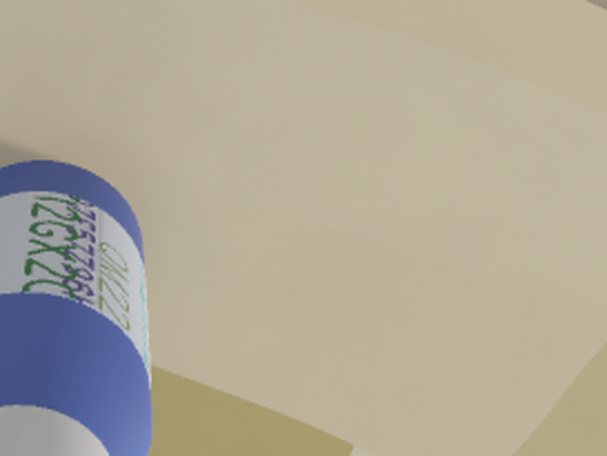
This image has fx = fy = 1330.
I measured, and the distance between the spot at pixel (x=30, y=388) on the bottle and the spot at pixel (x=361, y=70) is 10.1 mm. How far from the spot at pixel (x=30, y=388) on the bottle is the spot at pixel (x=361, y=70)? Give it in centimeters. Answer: I think there's been a mix-up: it looks like 10.1 cm, not 10.1 mm.
